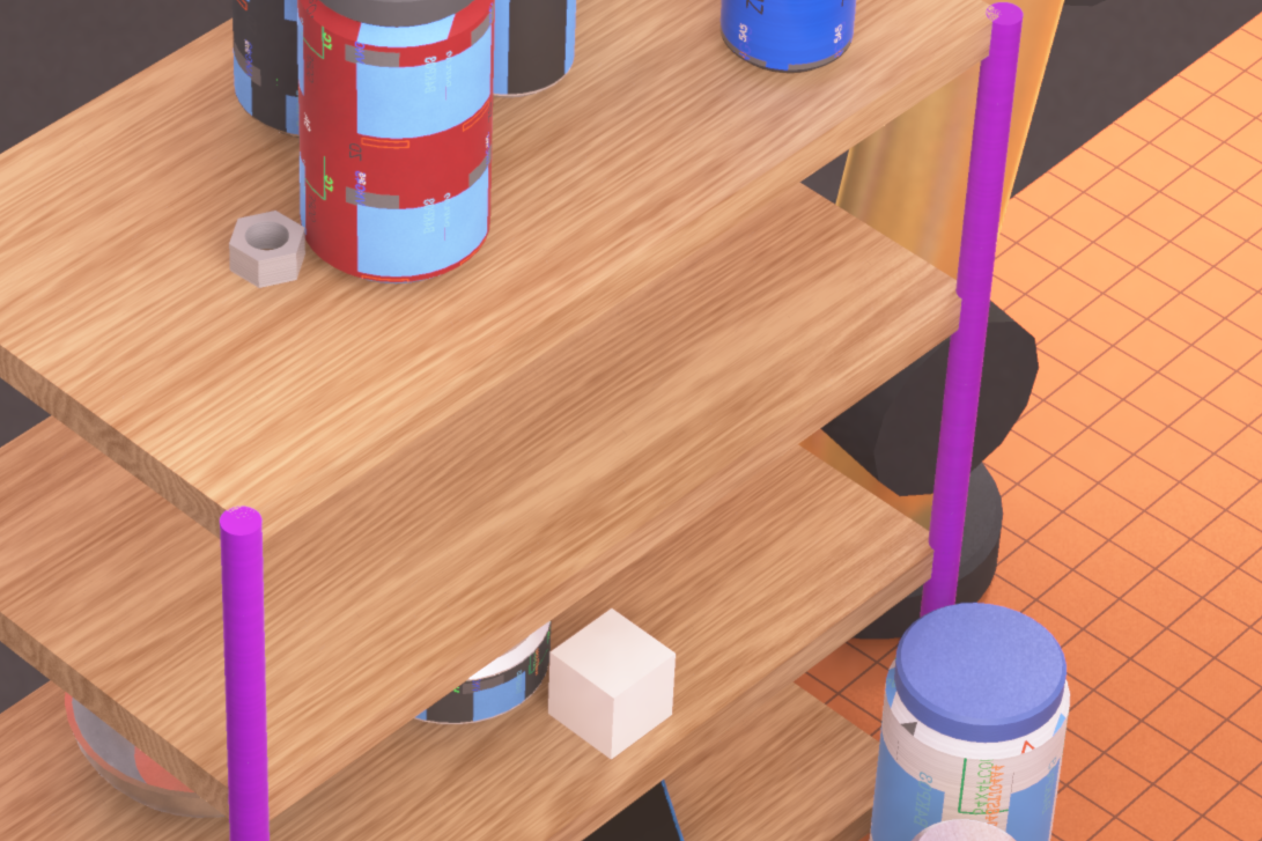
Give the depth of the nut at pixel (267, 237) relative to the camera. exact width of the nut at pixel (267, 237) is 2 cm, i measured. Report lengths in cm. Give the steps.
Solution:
True span = 2.0 cm (given)
Endpoints: (229, 249), (304, 249)
Apparent span = 304 - 229 = 75 px
Focal length ~ 4790 px
Distance = focal length * true span / apparent span = 4790 * 2.0 / 75 = 127.7 cm
